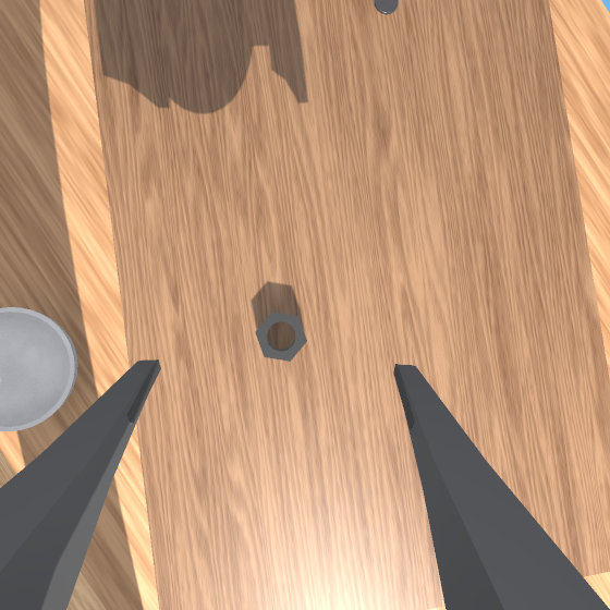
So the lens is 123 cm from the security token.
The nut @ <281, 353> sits 23.7 cm from the camera.
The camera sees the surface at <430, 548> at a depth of 25.6 cm.
